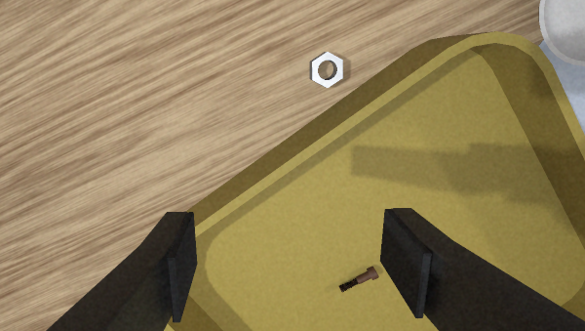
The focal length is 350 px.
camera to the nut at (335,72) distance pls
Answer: 223 millimeters
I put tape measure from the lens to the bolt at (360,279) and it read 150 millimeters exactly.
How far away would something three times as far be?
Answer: 450 millimeters
